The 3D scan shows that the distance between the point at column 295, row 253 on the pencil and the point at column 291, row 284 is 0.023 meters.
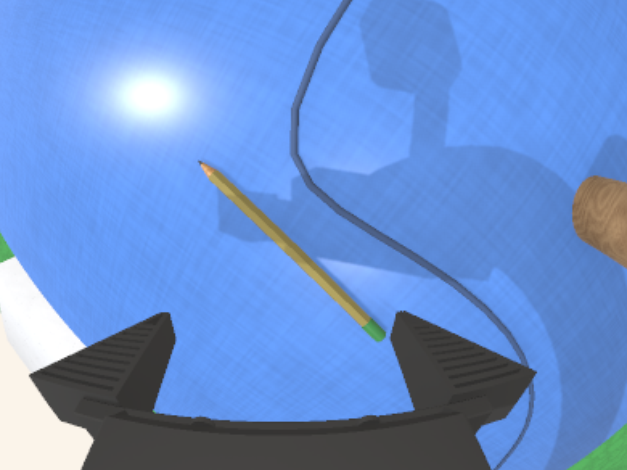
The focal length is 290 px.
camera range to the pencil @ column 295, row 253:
0.15 meters.
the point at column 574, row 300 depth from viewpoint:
0.126 meters.
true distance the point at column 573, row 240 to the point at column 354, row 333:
0.142 meters.
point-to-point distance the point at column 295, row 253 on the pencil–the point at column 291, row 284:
0.023 meters.
